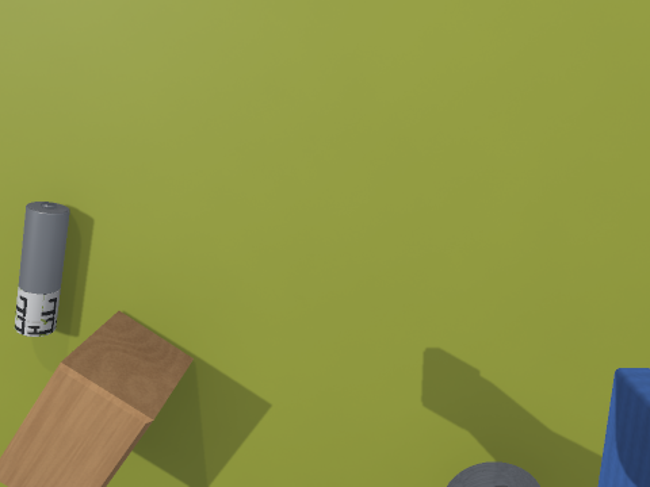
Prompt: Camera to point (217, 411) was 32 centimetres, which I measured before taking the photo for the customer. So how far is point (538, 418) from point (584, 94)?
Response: 17 centimetres.

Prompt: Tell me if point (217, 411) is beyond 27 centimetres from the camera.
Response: Yes.

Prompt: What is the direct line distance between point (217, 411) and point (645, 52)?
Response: 28 centimetres.

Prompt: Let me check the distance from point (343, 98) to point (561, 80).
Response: 10 centimetres.

